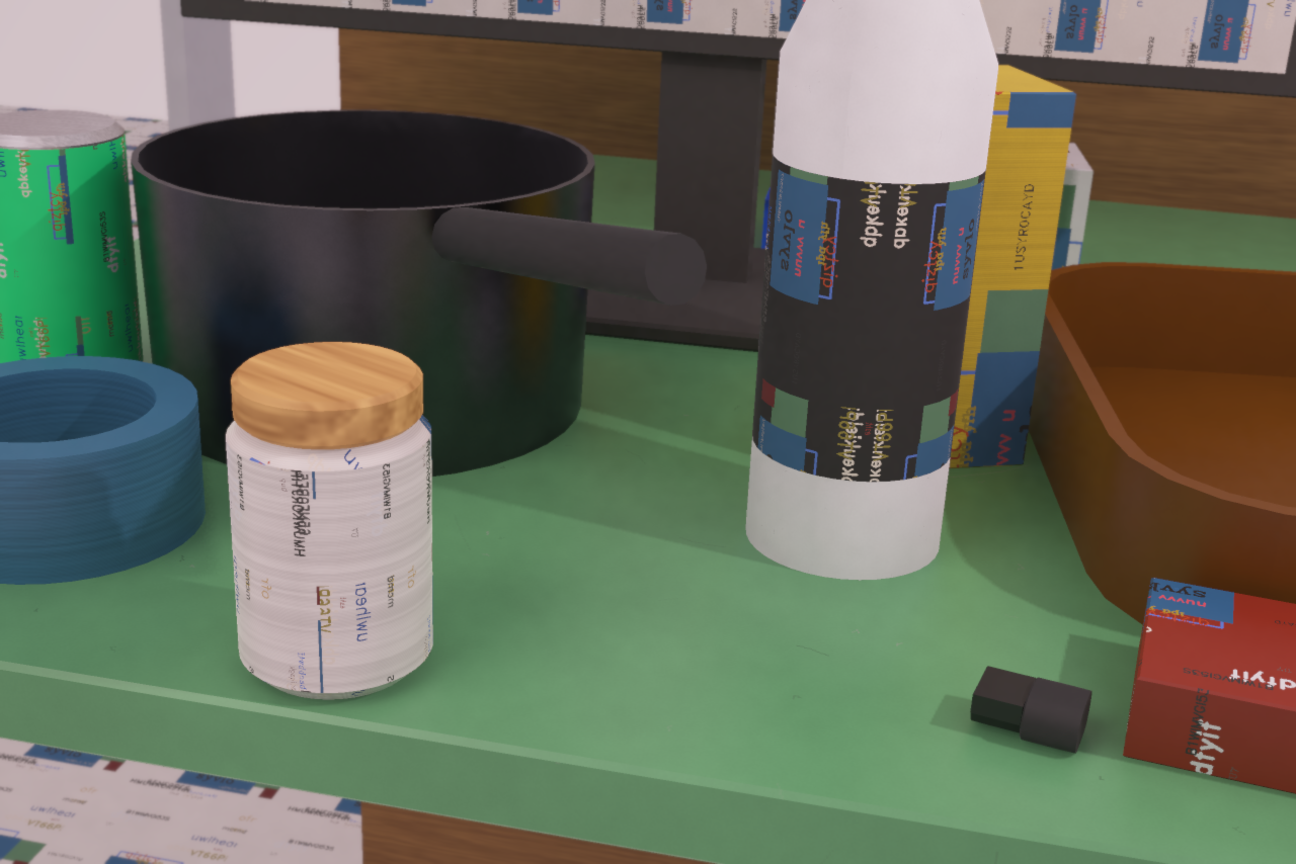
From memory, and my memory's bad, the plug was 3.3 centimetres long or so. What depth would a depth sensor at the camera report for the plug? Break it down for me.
Actual span ≈ 3.4 cm
Opposite edges: (973, 694), (1085, 722)
Span in pixels = √((1085 − 973)² + (722 − 694)²) = 115 px
Focal length ≈ 1600 px
Distance = focal length × actual span ÷ span in pixels = 1600 × 3.4 ÷ 115 = 47.3 cm
